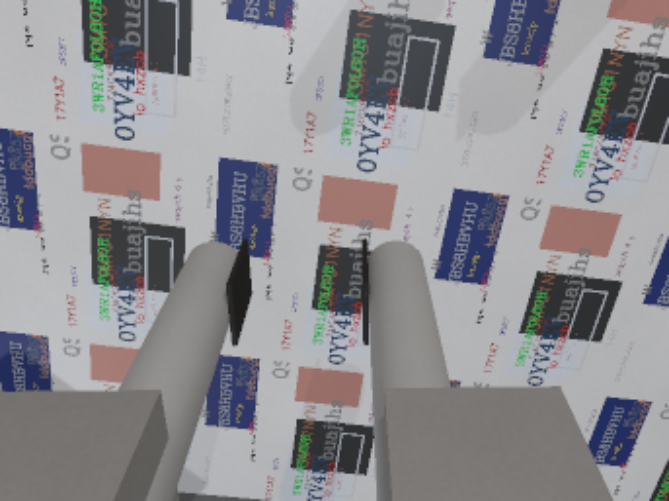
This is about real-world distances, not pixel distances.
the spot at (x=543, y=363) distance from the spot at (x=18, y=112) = 14 cm
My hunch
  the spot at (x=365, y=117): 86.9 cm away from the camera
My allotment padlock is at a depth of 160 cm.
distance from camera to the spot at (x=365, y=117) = 13.6 cm
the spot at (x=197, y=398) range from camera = 9.2 cm
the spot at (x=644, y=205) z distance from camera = 14.3 cm
